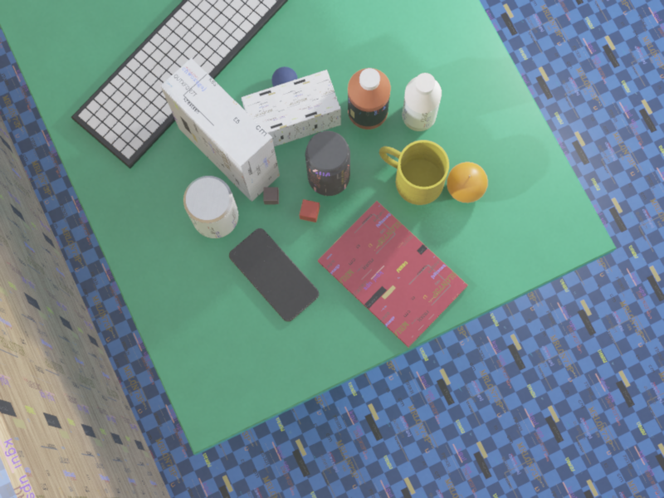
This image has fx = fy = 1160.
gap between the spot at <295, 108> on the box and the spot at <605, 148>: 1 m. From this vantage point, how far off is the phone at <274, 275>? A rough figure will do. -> 1.8 m.
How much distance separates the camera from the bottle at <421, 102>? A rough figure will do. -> 1.8 m.
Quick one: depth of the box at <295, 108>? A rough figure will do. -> 1.8 m.
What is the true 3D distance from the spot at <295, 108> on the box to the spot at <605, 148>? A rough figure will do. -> 1 m.
